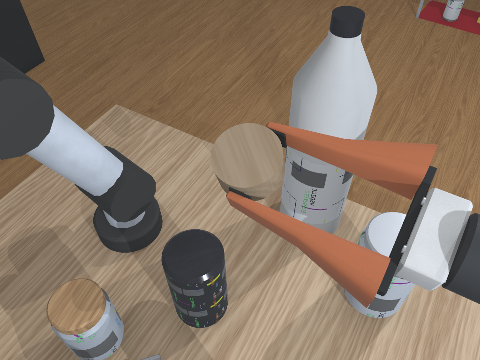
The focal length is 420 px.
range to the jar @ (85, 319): 41.8 centimetres.
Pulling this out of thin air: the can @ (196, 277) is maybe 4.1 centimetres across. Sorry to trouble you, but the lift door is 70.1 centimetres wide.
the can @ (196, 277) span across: 6.2 centimetres.
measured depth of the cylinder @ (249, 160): 28.7 centimetres.
